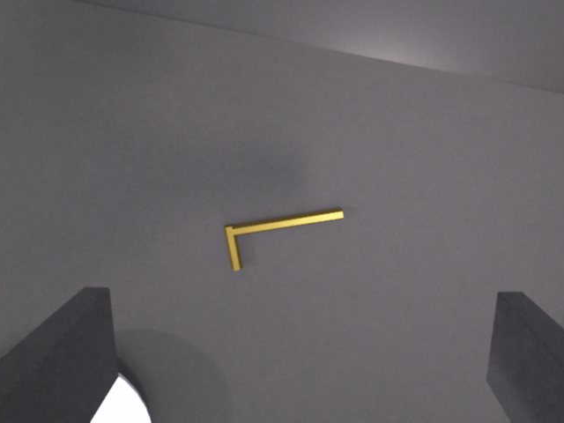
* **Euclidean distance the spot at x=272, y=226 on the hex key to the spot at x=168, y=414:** 13.5 cm
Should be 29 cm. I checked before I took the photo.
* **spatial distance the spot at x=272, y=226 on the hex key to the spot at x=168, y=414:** 29 cm
